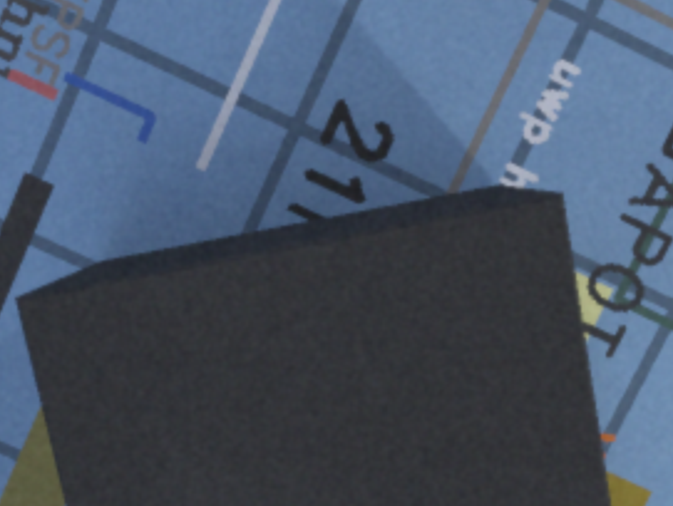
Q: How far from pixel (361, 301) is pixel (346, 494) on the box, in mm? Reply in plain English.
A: The direct distance between pixel (346, 494) on the box and pixel (361, 301) works out to 33 millimeters.
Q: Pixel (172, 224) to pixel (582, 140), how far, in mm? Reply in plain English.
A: Measured in 3D, the distance from pixel (172, 224) to pixel (582, 140) is 95 millimeters.
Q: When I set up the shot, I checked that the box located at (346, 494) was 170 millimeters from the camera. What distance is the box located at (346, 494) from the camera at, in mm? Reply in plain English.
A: Measured from the camera, the box located at (346, 494) is 170 millimeters away.
